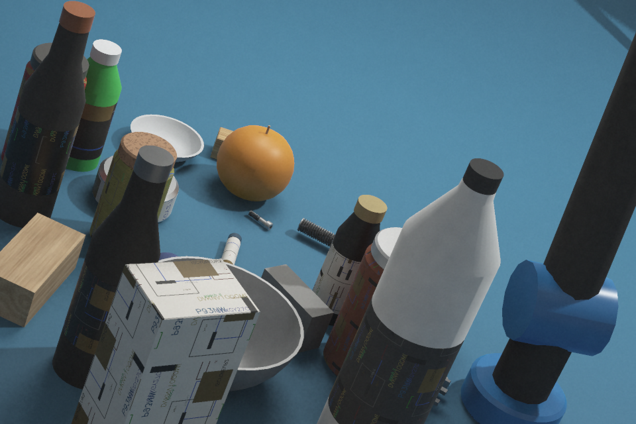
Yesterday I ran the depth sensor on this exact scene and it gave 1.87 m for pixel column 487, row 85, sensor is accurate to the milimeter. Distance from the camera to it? 1.87 m
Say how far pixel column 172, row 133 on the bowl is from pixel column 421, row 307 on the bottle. 0.46 m
